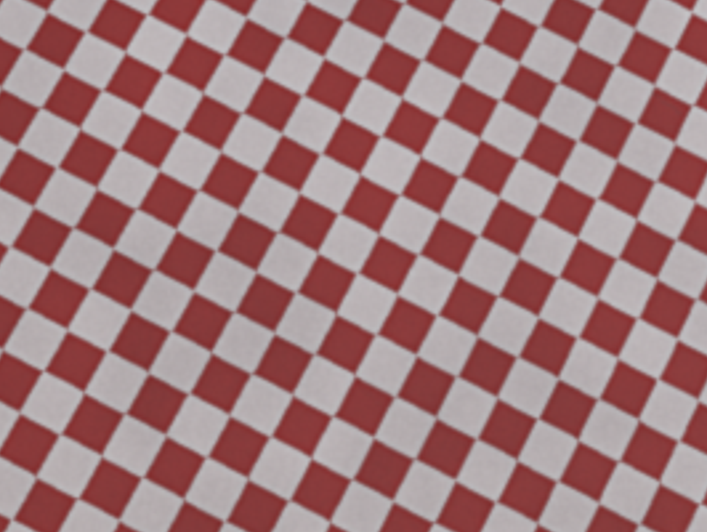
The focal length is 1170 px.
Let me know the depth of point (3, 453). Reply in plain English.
It's about 21.4 cm away.

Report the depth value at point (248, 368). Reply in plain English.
The depth is 21.4 cm.

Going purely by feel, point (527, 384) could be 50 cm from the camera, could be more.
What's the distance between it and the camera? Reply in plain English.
It's 21.2 cm away.

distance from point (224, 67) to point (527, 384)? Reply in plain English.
roughly 8.1 cm

